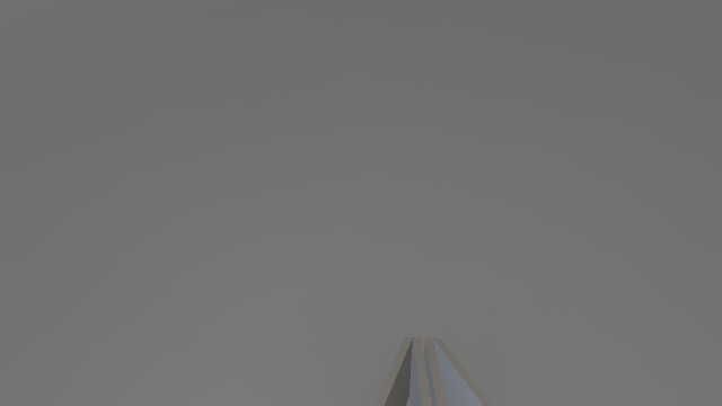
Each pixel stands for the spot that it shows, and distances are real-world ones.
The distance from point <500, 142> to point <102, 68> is 0.14 meters.
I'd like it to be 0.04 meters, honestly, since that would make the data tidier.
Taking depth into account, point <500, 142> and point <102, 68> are 0.14 meters apart.
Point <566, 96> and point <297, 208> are 0.09 meters apart.
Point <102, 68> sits 0.16 meters from the camera.
